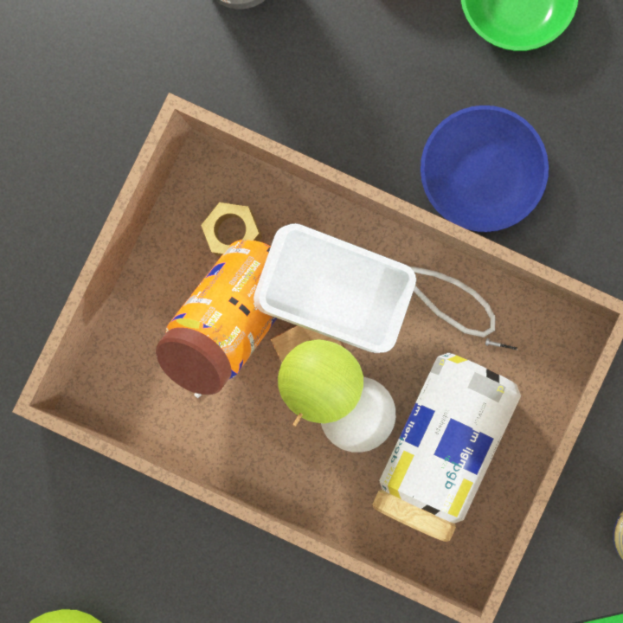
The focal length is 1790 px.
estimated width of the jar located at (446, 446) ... 0.07 m
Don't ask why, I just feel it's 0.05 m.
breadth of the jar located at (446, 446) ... 0.07 m
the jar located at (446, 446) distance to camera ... 1.3 m
